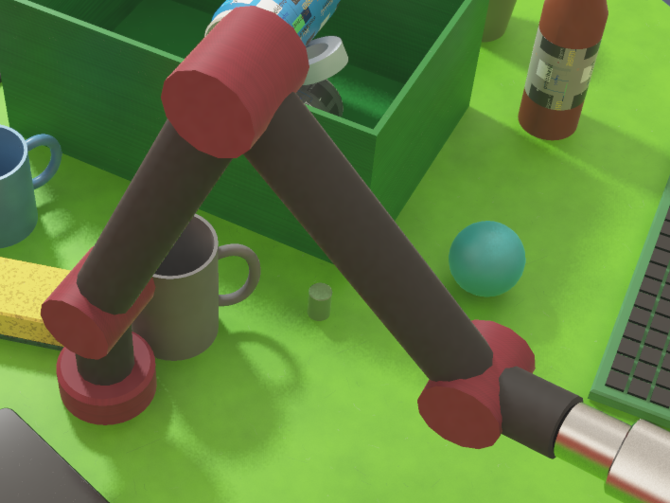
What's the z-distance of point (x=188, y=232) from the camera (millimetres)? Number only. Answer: 1075
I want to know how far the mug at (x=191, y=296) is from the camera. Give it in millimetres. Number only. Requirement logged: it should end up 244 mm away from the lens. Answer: 1034
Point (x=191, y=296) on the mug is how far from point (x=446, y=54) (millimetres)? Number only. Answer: 322
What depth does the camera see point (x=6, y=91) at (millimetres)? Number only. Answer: 1222
